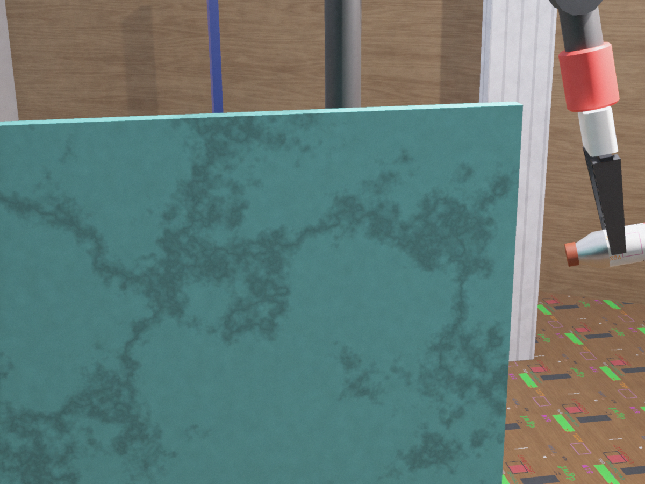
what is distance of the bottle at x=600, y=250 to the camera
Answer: 1.123 metres.
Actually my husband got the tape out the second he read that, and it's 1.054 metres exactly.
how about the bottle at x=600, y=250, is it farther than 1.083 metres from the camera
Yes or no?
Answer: No.
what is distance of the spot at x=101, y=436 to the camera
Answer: 0.821 metres.
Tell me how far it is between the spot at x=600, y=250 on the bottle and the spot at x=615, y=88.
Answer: 0.188 metres.
